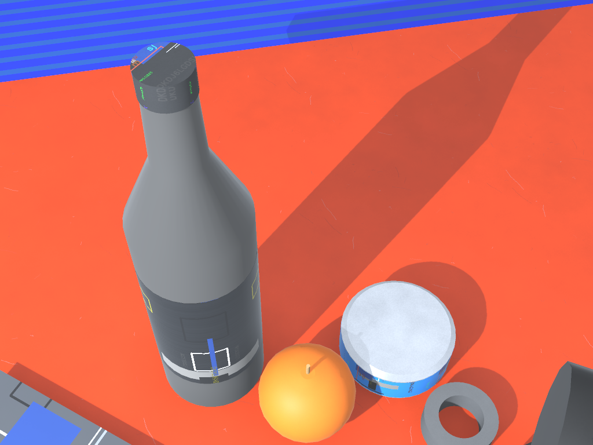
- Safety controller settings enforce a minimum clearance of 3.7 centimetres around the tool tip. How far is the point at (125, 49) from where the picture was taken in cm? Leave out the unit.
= 207.7
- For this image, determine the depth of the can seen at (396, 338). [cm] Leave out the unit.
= 57.7
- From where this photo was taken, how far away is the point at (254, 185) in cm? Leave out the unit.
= 70.6
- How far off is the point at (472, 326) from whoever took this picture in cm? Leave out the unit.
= 62.3
